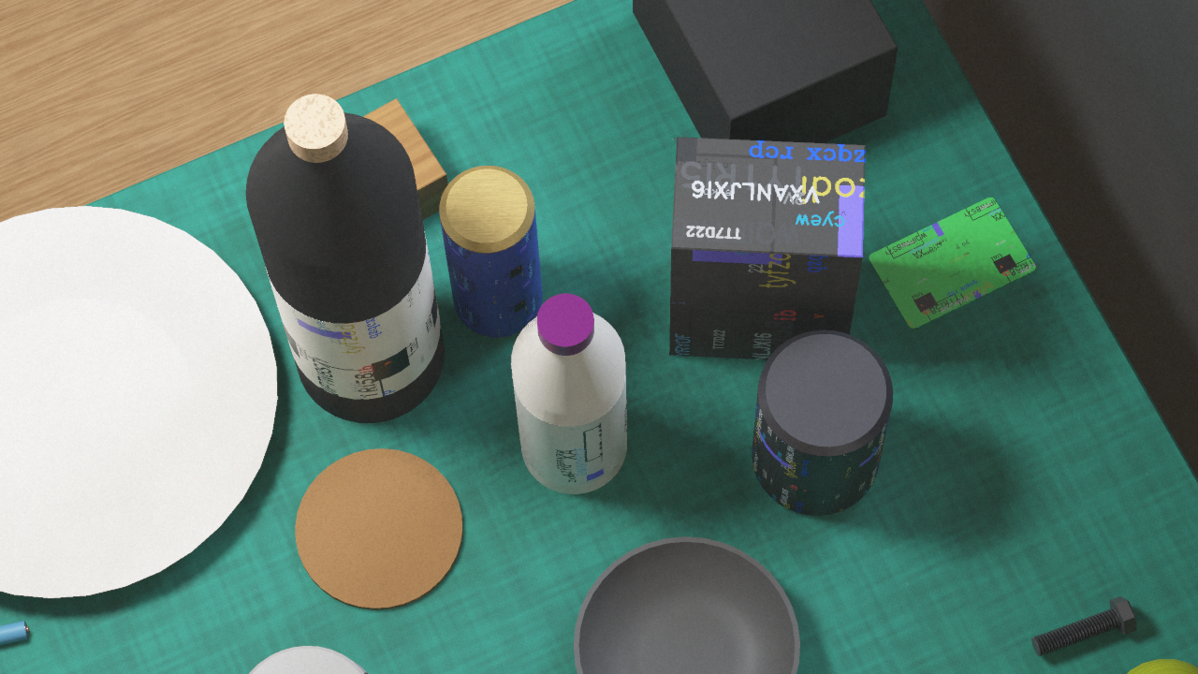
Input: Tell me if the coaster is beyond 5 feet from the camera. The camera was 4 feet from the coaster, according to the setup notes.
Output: No
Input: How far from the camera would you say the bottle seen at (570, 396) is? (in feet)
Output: 4
